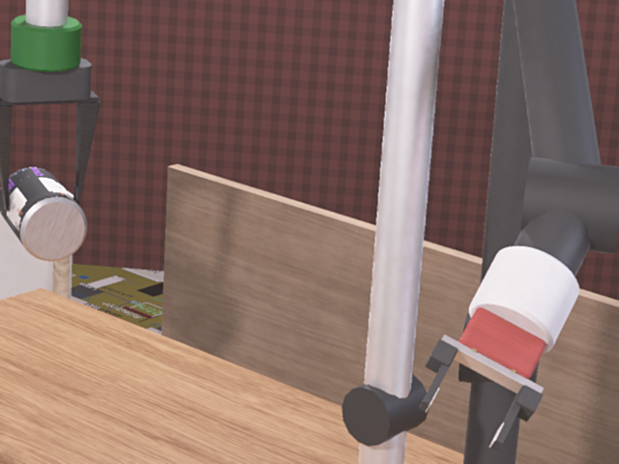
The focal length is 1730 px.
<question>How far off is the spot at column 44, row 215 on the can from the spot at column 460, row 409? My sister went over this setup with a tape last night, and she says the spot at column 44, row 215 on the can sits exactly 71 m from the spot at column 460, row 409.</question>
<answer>71 m can't be right. It looks like about 71cm.</answer>
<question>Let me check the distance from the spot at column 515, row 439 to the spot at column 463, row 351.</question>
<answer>47cm</answer>
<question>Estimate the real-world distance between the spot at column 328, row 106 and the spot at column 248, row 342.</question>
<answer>217cm</answer>
